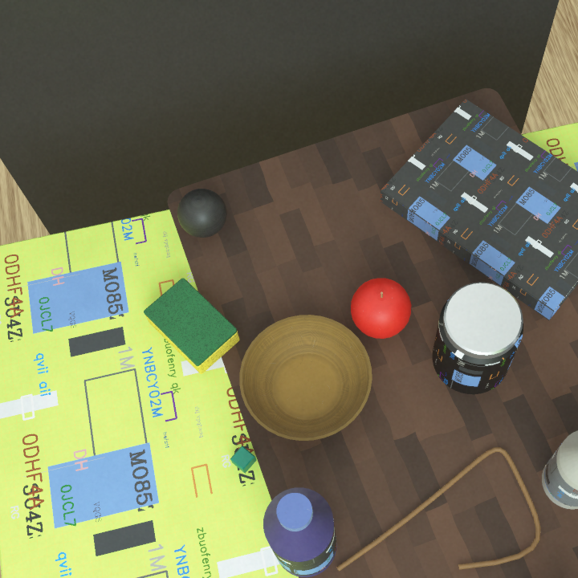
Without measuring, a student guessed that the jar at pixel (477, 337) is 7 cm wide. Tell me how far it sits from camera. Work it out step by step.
Physical size ≈ 8.2 cm
Edge pixels: (437, 329), (517, 346)
Size in pixels = √((517 − 437)² + (346 − 329)²) = 82 px
Focal length ≈ 920 px
Distance = focal length × physical size / size in pixels = 920 × 8.2 / 82 = 92.0 cm
